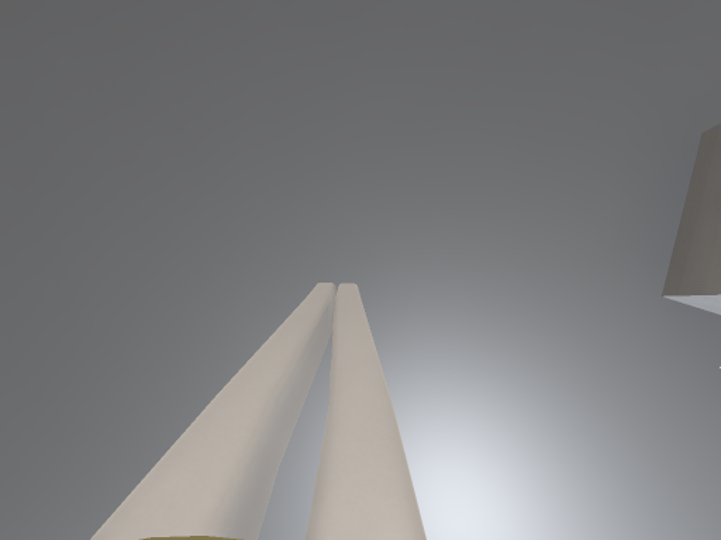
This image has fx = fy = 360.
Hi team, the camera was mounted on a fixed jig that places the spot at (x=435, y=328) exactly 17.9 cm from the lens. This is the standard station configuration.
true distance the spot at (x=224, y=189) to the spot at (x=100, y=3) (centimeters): 12.8
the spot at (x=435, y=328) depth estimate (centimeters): 17.9
